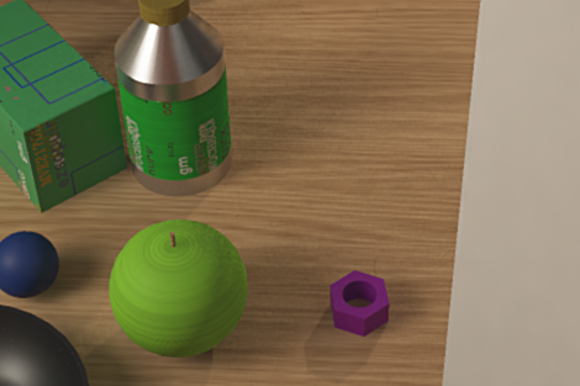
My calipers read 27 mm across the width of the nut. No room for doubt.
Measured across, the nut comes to 27 mm.
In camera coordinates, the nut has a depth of 609 mm.
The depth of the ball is 592 mm.
